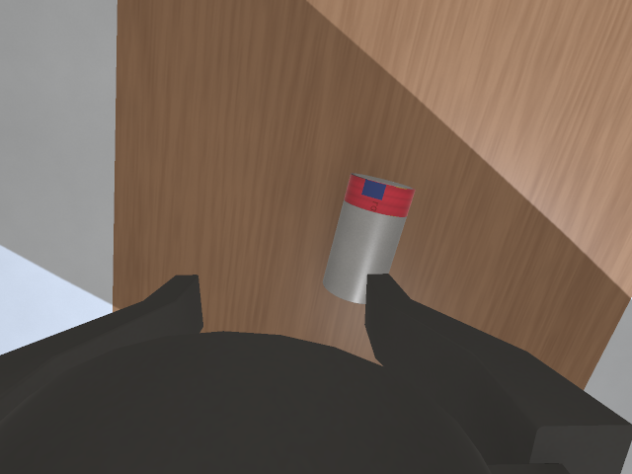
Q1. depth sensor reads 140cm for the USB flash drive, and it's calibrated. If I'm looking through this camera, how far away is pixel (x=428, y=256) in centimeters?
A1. ~18.8cm

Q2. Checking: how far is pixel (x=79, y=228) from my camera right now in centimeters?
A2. ~18.6cm

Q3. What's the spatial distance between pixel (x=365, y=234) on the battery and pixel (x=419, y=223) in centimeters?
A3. ~4.8cm

